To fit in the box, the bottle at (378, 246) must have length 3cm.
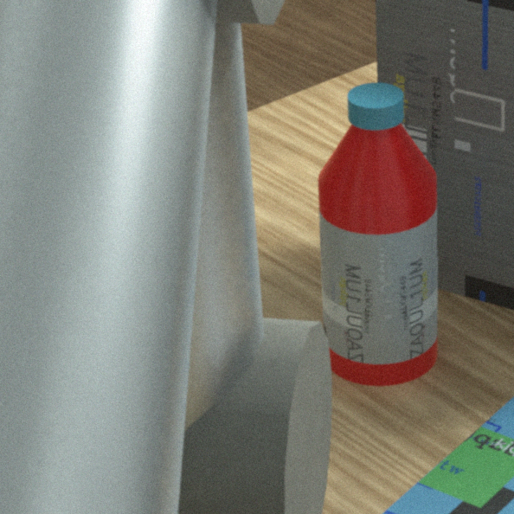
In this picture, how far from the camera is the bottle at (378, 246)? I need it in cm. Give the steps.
Physical span ≈ 17.2 cm
Endpoints: (376, 82), (378, 385)
Span in the image = √((378 - 376)² + (385 - 82)²) = 303 px
Focal length ≈ 2160 px
Distance from the camera = focal length × physical span / span in the image = 2160 × 17.2 / 303 = 122.6 cm
